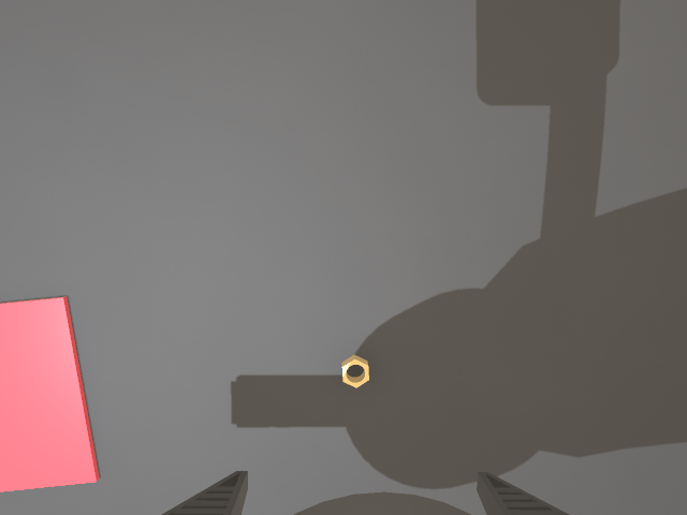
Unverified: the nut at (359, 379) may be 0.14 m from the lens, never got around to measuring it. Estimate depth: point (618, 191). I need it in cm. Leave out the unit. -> 16.2
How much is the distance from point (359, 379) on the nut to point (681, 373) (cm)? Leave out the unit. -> 12.5
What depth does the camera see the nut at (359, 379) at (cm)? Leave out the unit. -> 16.5
